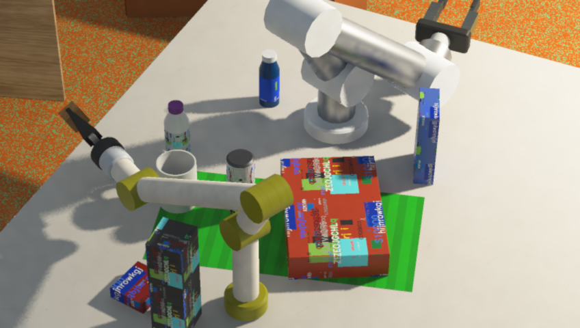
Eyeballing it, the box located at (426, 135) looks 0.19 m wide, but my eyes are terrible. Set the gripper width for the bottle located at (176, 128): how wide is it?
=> Approximately 0.05 m.
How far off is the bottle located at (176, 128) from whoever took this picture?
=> Approximately 2.75 m.
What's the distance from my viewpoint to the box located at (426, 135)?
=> Approximately 2.69 m.
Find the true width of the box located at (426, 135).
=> Approximately 0.04 m.
